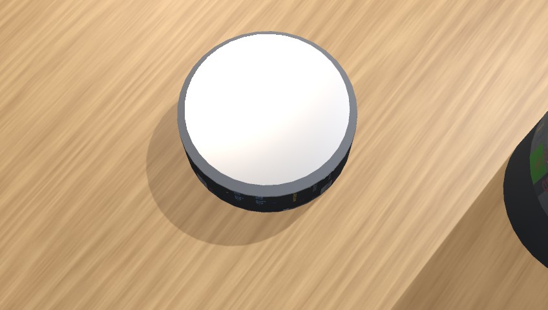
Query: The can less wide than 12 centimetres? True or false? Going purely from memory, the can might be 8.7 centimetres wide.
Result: true
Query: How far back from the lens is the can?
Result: 32.8 centimetres
